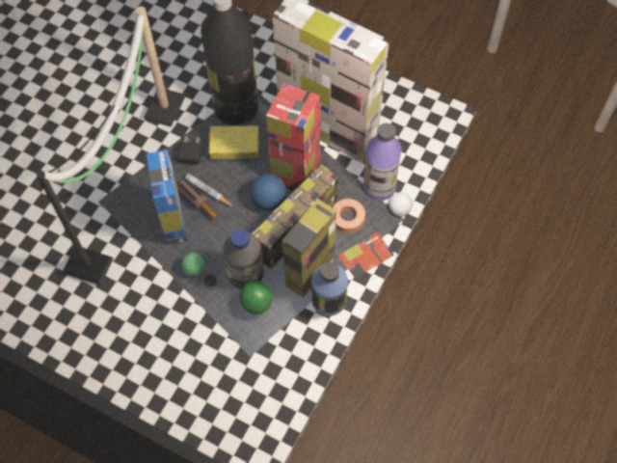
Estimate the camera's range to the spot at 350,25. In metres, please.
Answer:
roughly 1.49 m
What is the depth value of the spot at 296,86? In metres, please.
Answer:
roughly 1.64 m
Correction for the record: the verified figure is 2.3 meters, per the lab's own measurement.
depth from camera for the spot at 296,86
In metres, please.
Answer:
2.3 m
